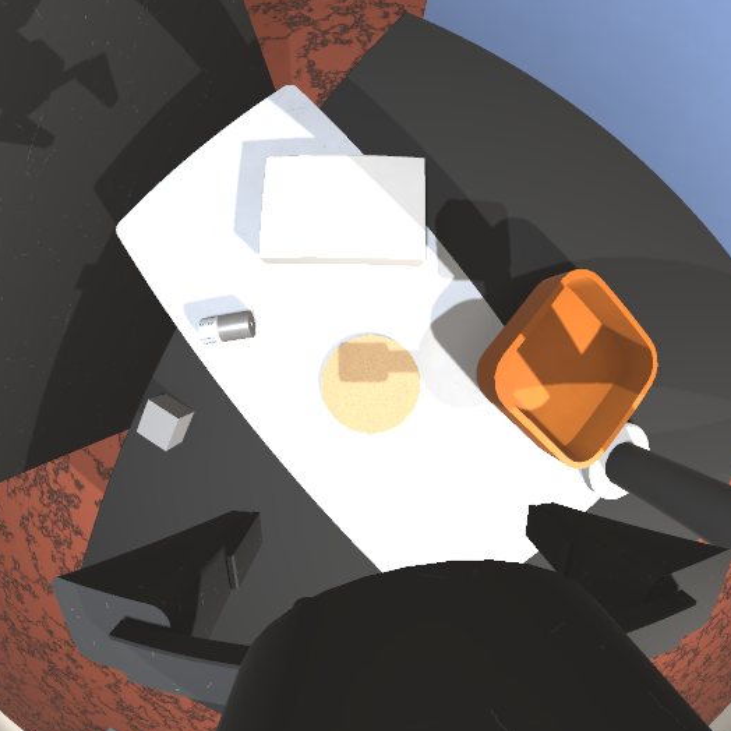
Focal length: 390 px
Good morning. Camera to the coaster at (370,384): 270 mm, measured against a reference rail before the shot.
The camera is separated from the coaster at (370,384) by 270 mm.
